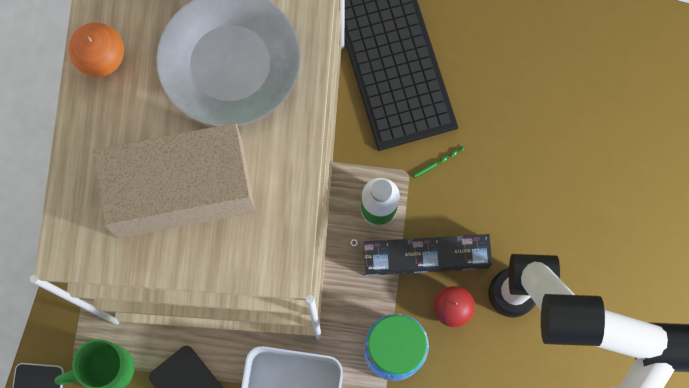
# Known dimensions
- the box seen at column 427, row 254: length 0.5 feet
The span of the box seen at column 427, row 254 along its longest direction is 0.5 feet.
